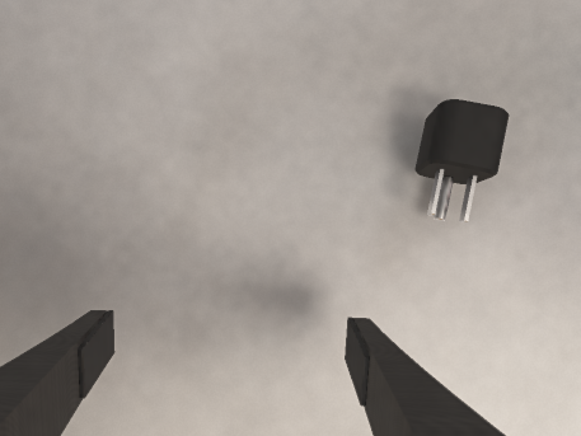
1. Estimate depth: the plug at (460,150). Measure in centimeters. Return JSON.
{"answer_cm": 17}
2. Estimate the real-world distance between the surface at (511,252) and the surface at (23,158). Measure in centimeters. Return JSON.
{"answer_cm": 23.5}
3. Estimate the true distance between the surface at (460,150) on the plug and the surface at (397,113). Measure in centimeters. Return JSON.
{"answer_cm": 4.5}
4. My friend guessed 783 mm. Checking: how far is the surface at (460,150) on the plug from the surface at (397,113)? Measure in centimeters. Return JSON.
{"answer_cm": 4.5}
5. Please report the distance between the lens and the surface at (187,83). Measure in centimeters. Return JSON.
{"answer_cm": 21.3}
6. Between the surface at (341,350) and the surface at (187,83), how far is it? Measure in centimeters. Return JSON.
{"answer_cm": 14.5}
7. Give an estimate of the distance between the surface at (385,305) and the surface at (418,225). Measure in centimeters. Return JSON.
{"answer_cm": 3.9}
